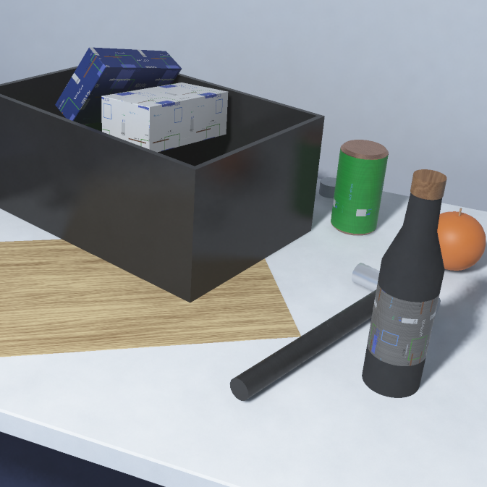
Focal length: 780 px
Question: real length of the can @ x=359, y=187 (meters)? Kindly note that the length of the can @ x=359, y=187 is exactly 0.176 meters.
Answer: 0.176 meters.

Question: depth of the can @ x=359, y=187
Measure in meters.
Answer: 1.408 meters.

